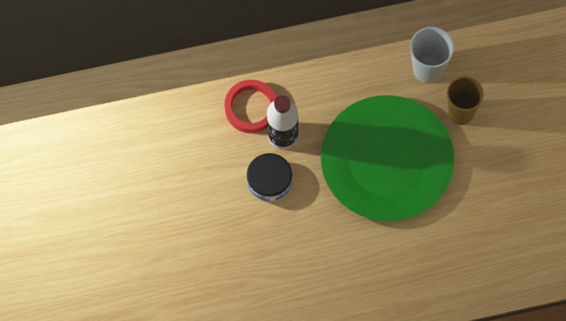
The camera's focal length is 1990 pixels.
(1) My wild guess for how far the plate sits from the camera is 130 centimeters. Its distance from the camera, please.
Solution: 371 centimeters
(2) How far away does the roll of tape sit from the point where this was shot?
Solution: 374 centimeters
